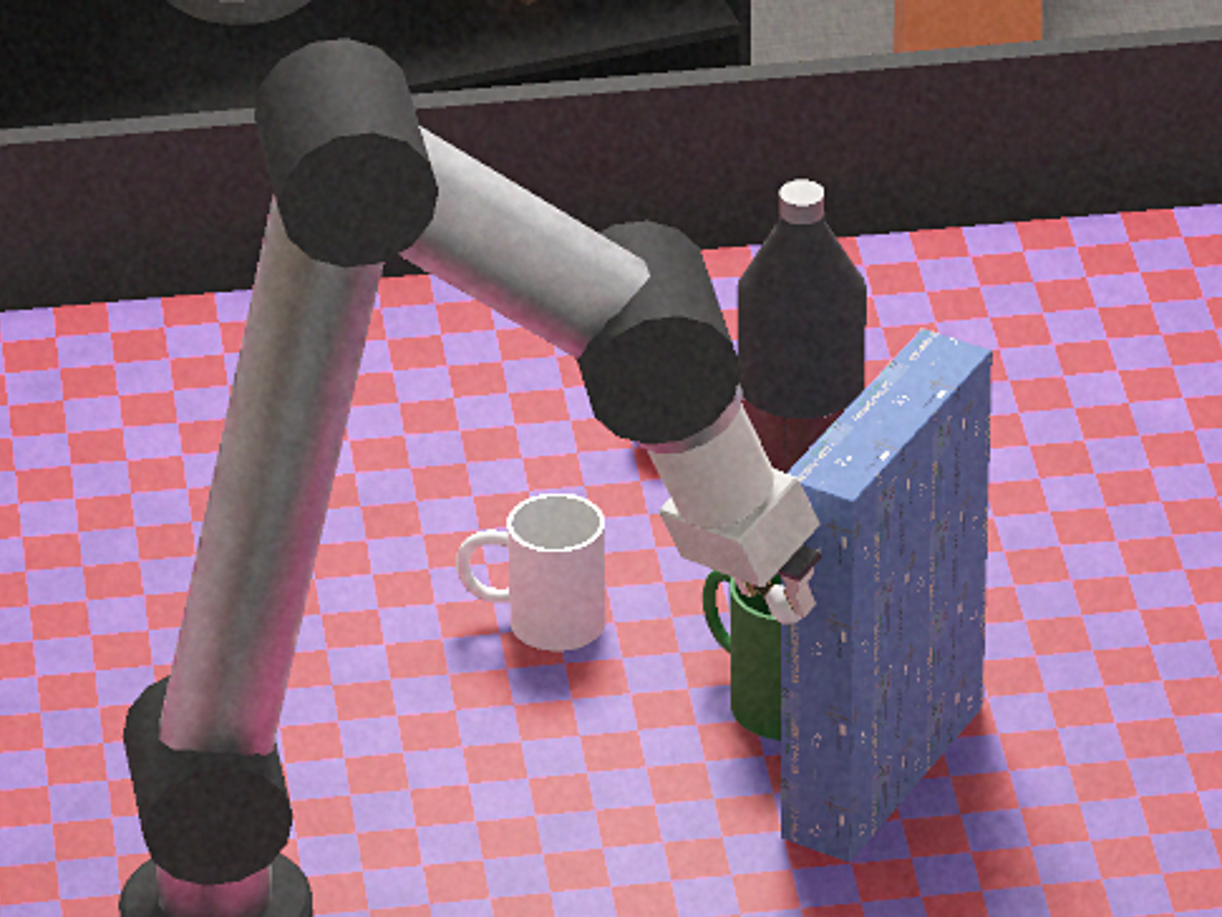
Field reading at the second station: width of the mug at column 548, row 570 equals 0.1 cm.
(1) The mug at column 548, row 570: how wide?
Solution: I think there's been a mix-up: it looks like 0.1m, not 0.1 cm.
